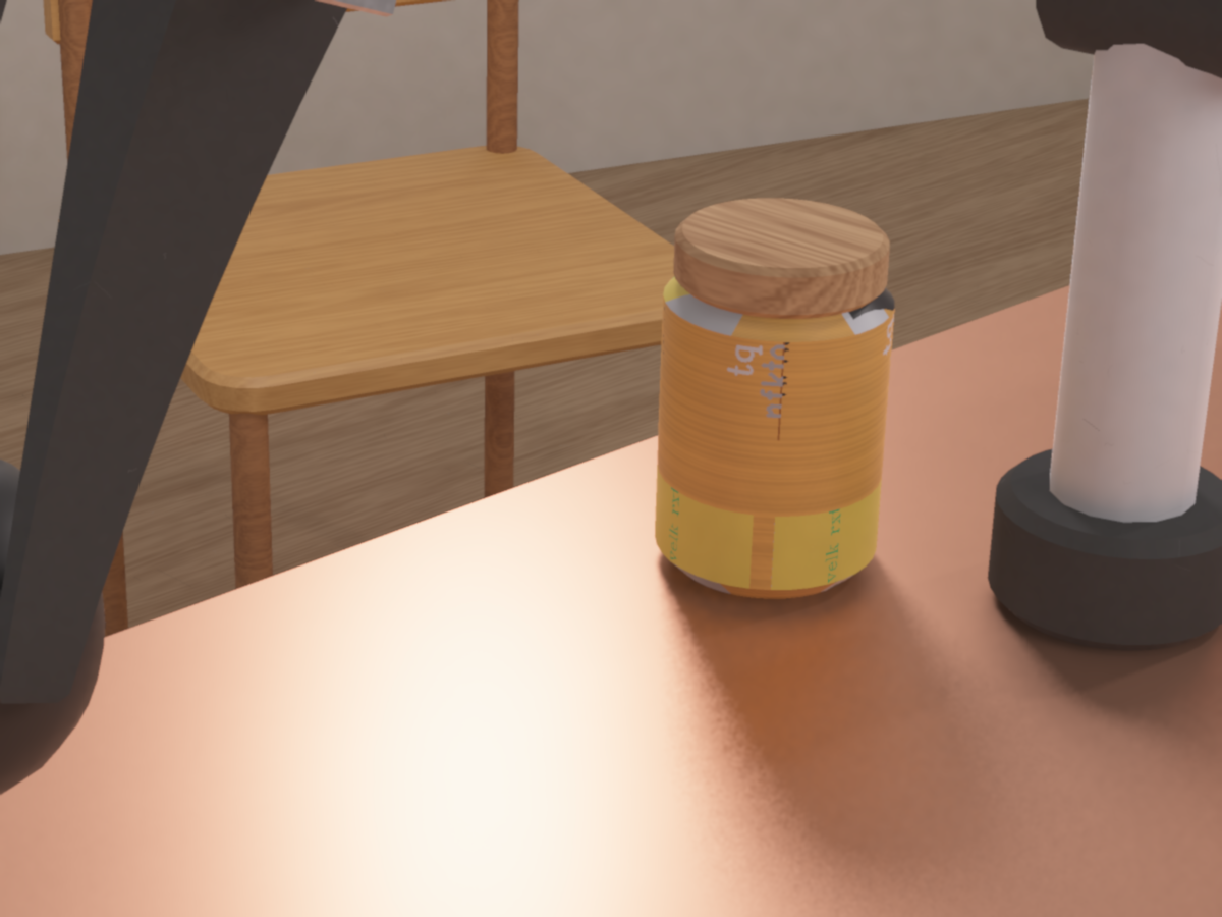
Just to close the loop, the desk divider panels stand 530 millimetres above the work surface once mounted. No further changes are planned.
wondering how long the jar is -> close to 116 millimetres
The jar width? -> roughly 65 millimetres
